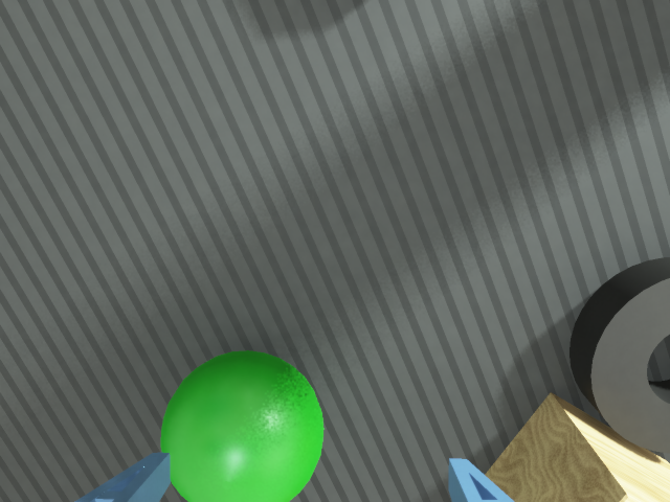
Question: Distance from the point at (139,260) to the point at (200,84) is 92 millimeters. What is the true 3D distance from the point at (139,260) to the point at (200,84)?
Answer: 92 millimeters

